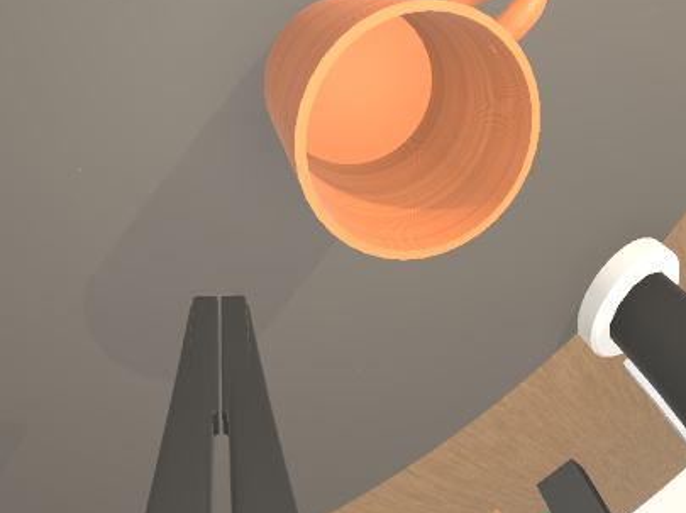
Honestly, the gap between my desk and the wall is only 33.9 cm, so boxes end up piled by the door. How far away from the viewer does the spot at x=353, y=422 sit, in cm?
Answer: 31.3
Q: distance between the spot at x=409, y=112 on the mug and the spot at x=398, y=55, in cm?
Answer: 2.6
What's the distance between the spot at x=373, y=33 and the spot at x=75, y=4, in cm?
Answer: 12.3
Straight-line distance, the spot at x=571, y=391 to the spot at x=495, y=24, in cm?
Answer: 197.8
